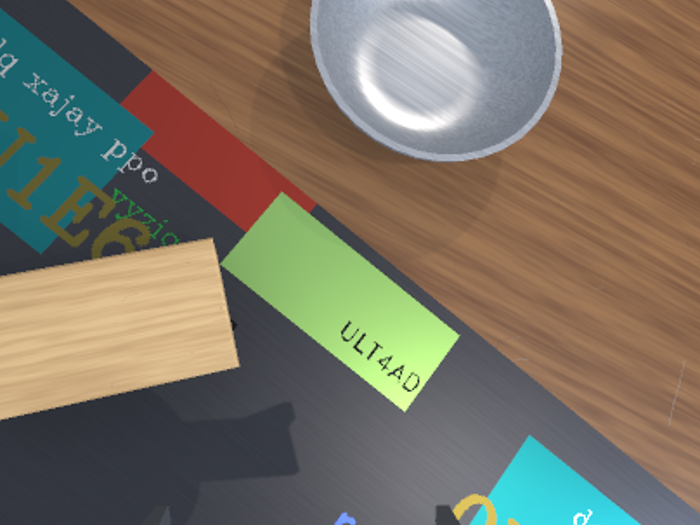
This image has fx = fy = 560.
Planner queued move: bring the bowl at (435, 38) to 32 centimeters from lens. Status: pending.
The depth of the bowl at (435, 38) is 28 centimeters.
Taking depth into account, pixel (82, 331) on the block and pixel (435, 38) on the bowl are 21 centimeters apart.
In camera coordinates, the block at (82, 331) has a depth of 19 centimeters.
